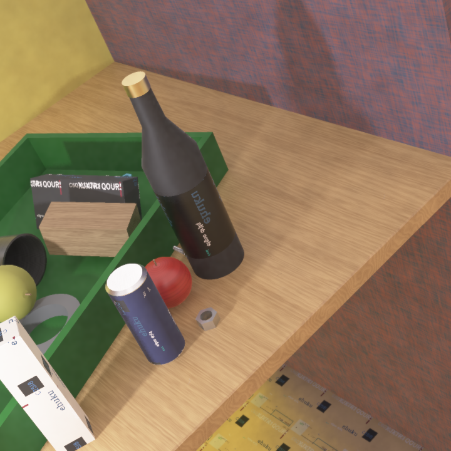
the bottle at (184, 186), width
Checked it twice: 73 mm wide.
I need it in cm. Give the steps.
Real size ≈ 7.3 cm, as given
No estimate is needed, so the answer is 7.3 cm.
